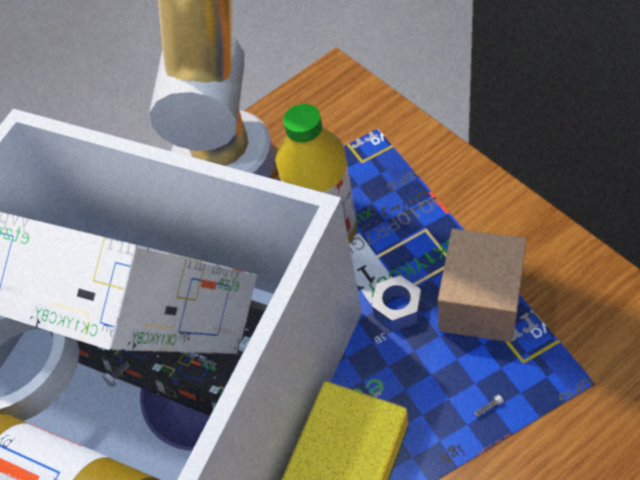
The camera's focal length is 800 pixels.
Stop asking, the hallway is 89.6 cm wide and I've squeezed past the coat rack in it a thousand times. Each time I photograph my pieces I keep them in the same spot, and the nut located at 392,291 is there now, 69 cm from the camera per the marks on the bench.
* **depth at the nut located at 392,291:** 69 cm
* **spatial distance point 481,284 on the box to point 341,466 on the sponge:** 17.9 cm
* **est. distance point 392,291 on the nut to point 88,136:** 28.2 cm
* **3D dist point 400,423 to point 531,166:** 64.9 cm
